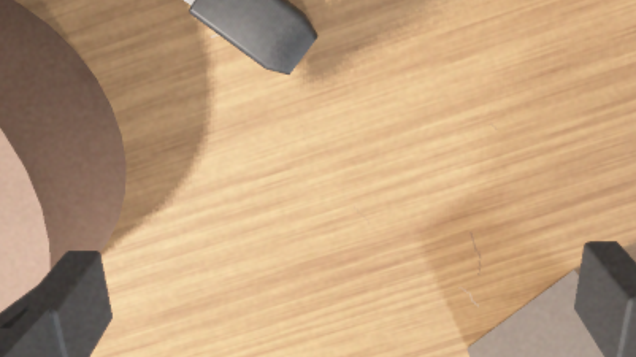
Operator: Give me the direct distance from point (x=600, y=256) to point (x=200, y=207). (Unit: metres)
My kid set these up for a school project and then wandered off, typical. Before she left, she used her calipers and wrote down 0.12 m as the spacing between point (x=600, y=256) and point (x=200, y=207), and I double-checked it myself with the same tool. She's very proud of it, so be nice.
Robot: You said it's 0.12 m.
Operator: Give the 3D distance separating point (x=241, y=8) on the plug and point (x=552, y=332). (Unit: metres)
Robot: It comes to 0.13 m.
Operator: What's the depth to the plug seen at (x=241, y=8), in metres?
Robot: It's 0.15 m away.
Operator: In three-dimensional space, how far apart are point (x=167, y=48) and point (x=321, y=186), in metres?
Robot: I get 0.06 m.
